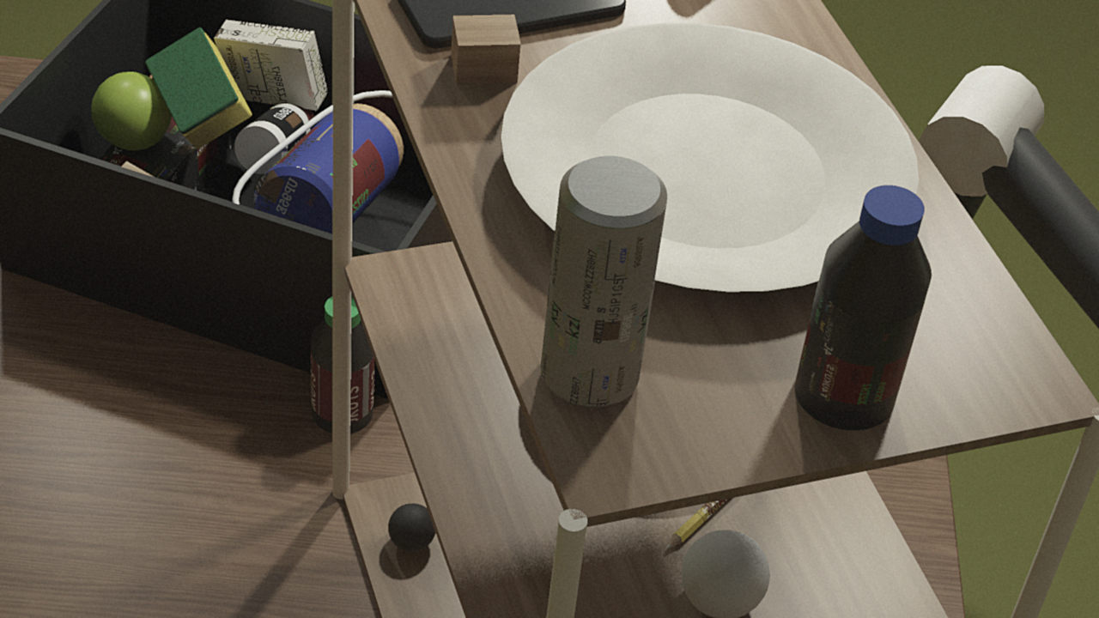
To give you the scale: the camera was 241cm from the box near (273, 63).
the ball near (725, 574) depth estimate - 160cm.
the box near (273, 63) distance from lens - 241cm.
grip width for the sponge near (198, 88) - 8cm.
